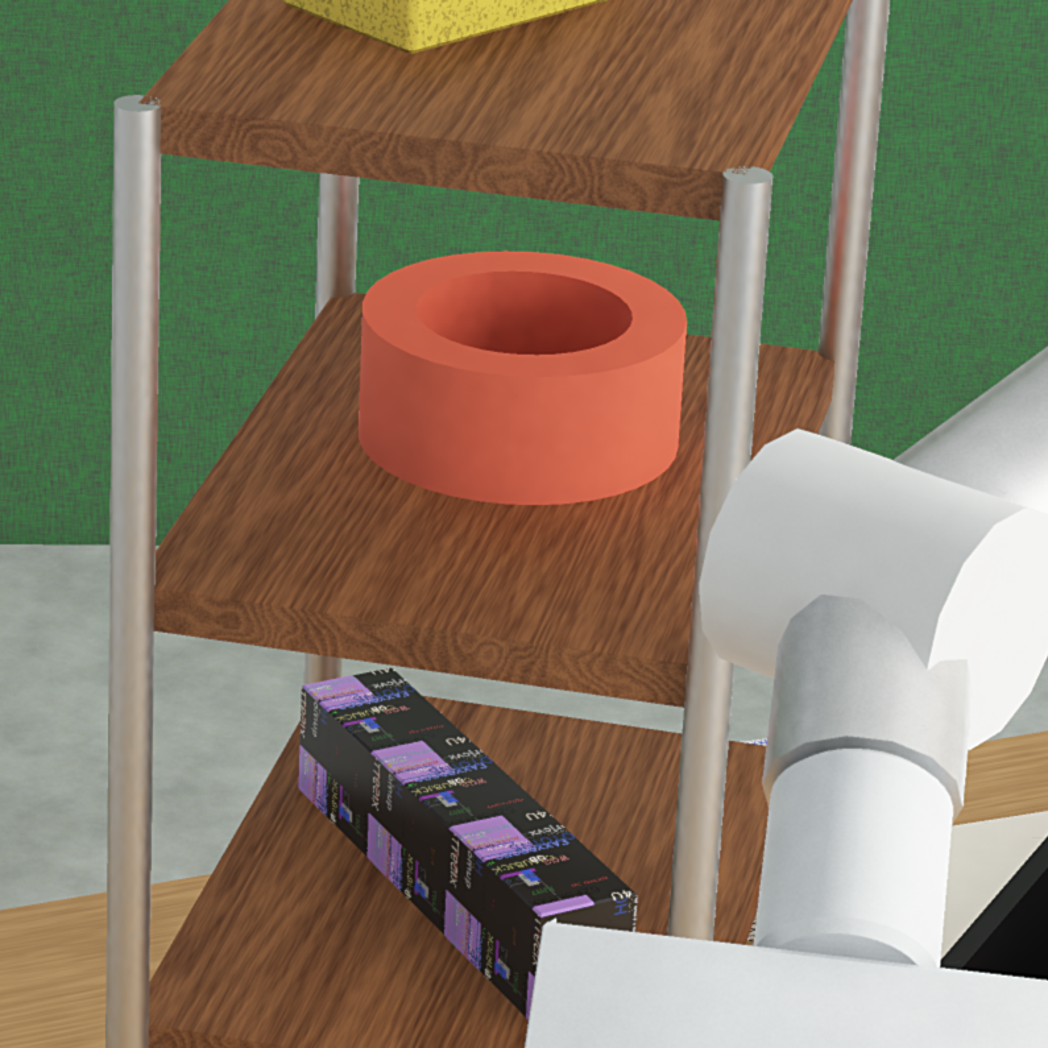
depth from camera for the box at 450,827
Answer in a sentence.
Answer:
The camera is separated from the box at 450,827 by 1.59 m.
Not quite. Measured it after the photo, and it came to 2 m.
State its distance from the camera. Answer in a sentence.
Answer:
The depth of the box at 450,827 is 2 m.
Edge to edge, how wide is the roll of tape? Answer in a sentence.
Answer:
The width of the roll of tape is 0.14 m.
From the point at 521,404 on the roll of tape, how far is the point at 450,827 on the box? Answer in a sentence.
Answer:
Measured point to point, the point at 521,404 on the roll of tape and the point at 450,827 on the box are 0.2 m apart.
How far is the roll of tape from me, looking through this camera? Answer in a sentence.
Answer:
Along the camera's viewing axis, the roll of tape is 1.92 m out.
